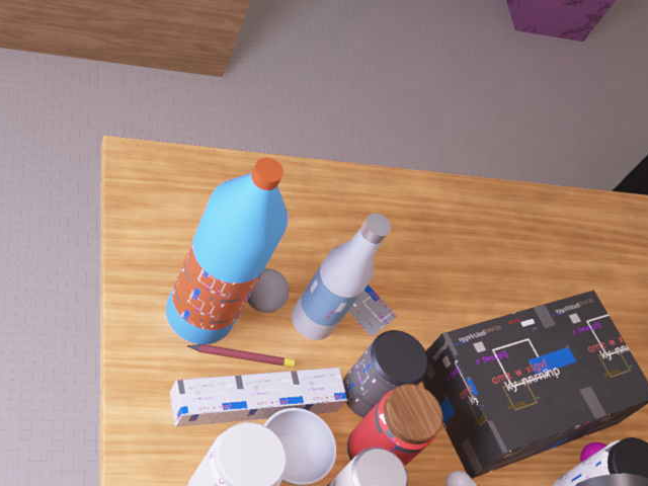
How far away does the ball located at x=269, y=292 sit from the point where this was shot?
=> 124.1 centimetres
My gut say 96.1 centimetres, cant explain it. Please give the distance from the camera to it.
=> 124.1 centimetres
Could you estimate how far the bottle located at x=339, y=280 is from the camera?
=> 117.4 centimetres
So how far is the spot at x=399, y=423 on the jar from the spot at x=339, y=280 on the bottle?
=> 18 centimetres
